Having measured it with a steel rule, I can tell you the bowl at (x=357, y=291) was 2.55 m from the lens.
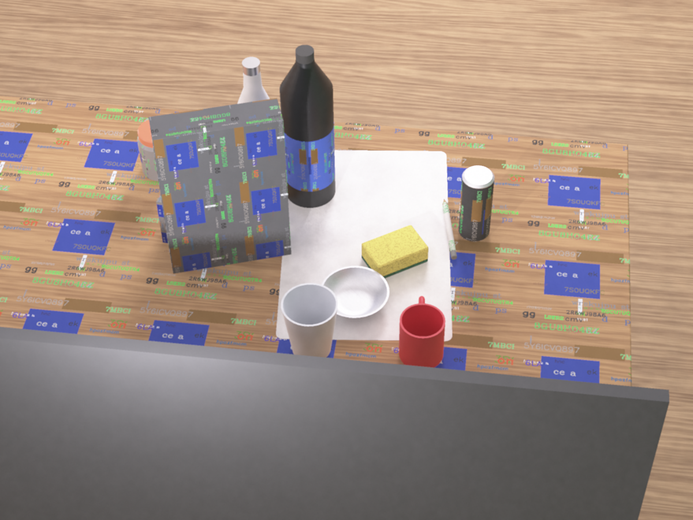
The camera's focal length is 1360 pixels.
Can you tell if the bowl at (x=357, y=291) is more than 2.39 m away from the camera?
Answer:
yes
